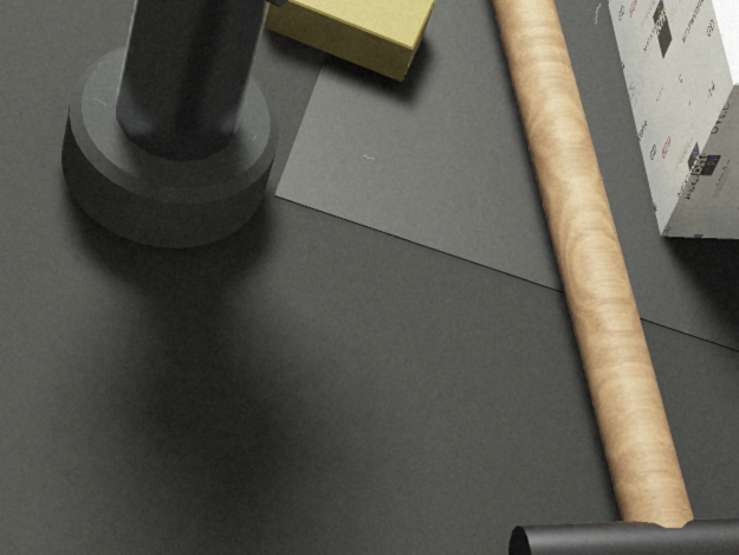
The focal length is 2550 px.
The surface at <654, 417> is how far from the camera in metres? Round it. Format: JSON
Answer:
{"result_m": 0.93}
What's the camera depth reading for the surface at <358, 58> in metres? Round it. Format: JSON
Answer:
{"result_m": 1.03}
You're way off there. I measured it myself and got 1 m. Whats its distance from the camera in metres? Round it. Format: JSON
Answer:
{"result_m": 1}
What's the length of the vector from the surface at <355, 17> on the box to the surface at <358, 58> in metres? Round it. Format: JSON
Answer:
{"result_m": 0.02}
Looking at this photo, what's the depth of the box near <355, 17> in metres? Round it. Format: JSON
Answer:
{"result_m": 0.99}
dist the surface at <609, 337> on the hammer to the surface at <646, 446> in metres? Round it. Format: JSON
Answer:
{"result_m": 0.05}
